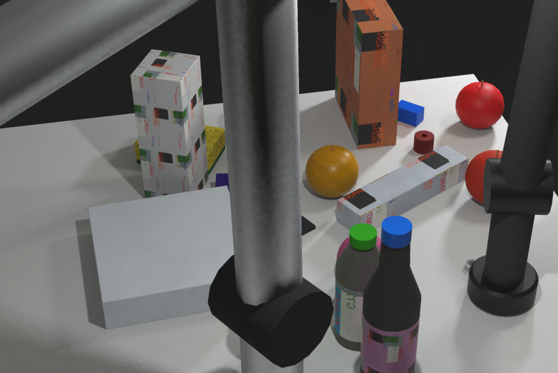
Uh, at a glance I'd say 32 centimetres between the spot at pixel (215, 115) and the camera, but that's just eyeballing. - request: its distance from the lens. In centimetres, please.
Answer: 158.4
